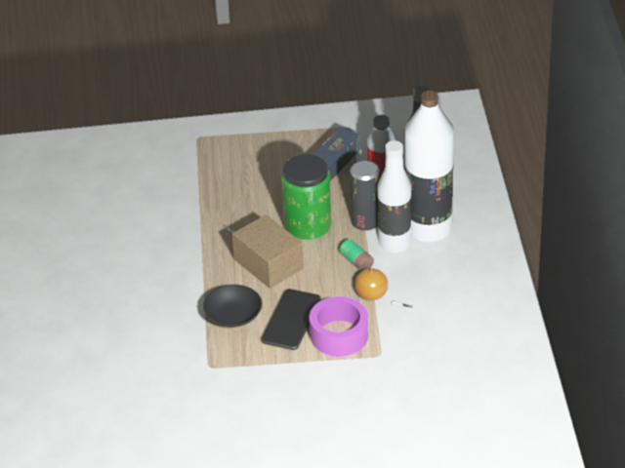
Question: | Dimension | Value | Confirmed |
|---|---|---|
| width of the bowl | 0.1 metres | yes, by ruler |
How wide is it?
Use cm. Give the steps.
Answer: Physical size = 10.0 cm (from the question)
No estimate is needed, so the answer is 10.0 cm.
